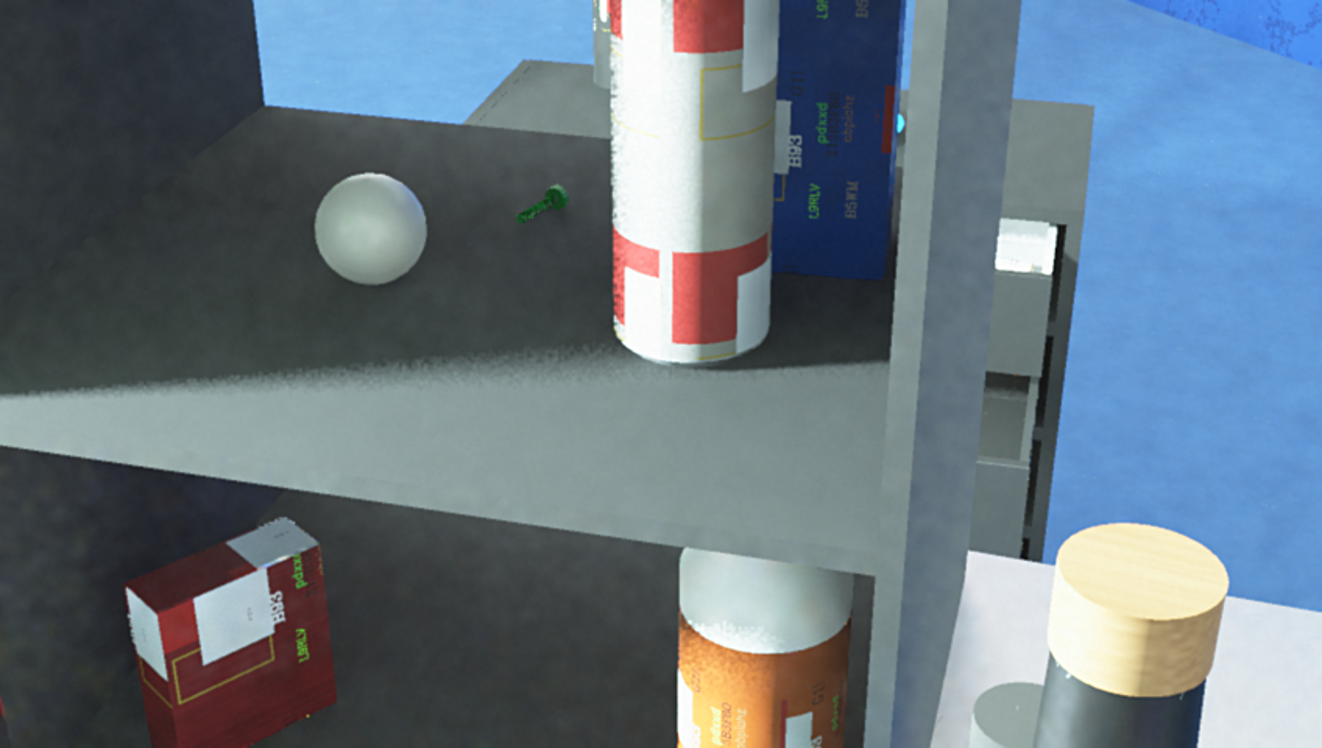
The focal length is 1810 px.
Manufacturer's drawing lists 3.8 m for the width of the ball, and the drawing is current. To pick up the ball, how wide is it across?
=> It looks closer to 3.8 cm, so I'd double-check that 3.8 m.
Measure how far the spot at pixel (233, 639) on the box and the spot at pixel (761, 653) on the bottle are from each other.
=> 21.3 cm
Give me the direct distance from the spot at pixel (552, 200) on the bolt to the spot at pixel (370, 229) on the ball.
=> 10 cm
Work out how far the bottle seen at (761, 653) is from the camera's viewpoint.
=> 63 cm
